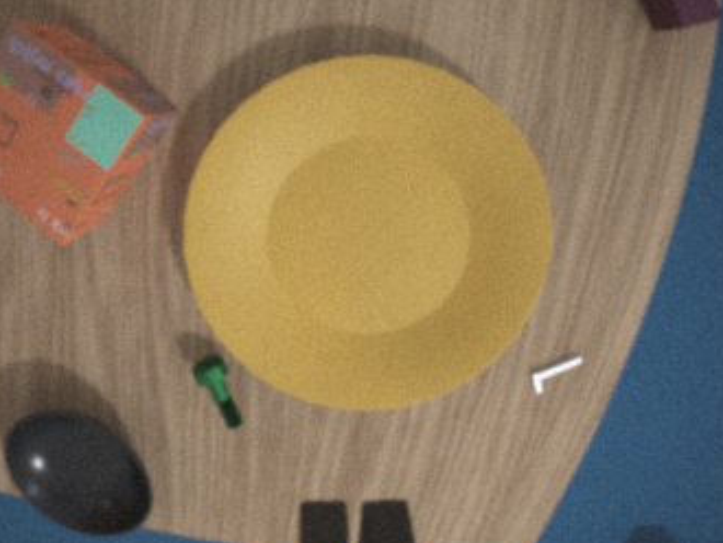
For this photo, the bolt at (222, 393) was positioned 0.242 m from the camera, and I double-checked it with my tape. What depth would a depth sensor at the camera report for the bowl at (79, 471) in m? 0.267
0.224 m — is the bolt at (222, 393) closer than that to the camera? No
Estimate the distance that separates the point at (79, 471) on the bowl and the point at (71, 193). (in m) 0.18
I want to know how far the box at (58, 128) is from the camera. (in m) 0.166
